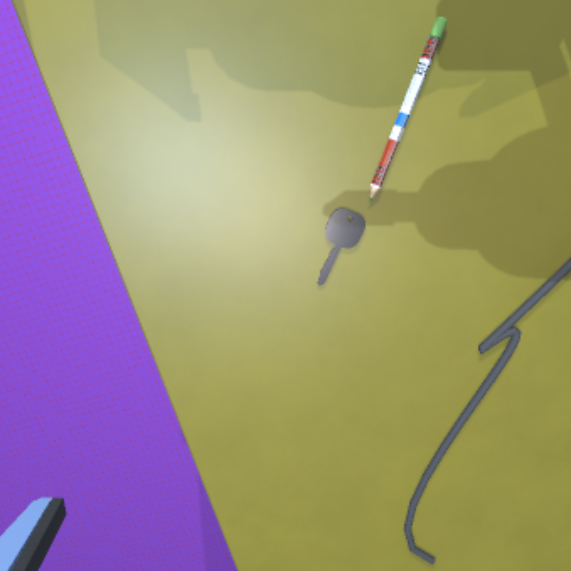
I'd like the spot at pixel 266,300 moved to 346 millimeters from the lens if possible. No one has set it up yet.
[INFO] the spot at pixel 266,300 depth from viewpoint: 401 millimeters
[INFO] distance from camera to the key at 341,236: 384 millimeters
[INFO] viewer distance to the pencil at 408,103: 356 millimeters
